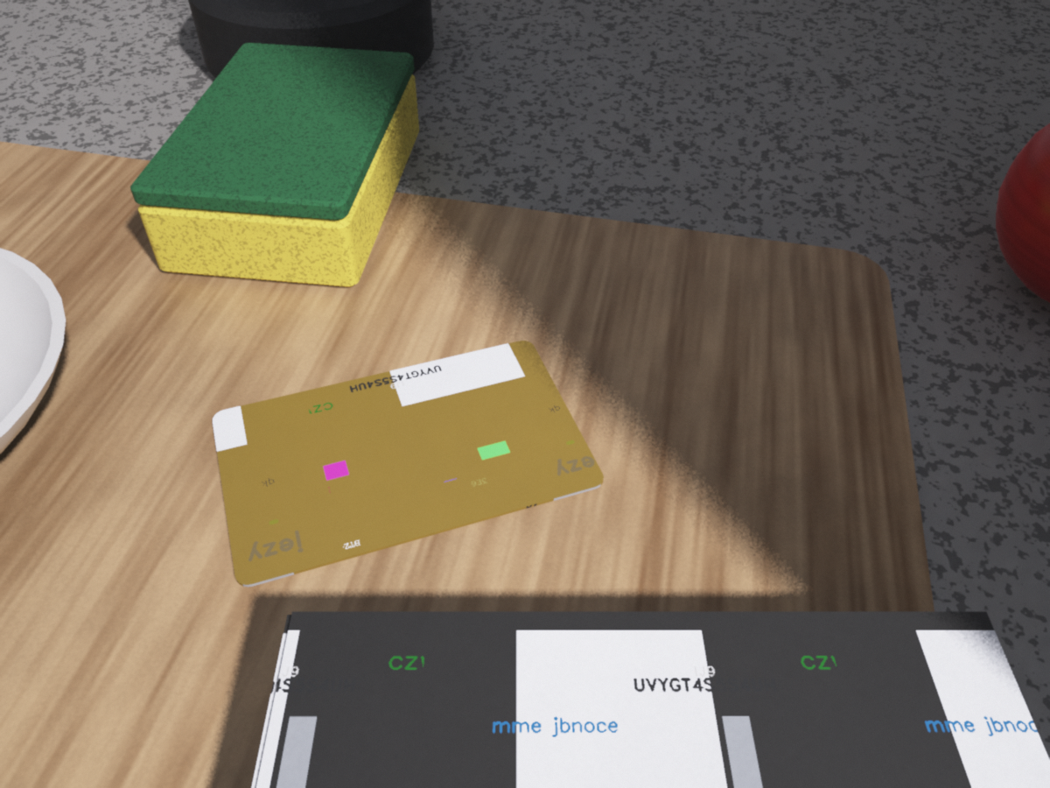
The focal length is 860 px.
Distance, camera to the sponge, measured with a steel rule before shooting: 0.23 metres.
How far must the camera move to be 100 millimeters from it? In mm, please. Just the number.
130
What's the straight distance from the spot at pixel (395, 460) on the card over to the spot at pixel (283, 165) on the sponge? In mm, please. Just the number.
90
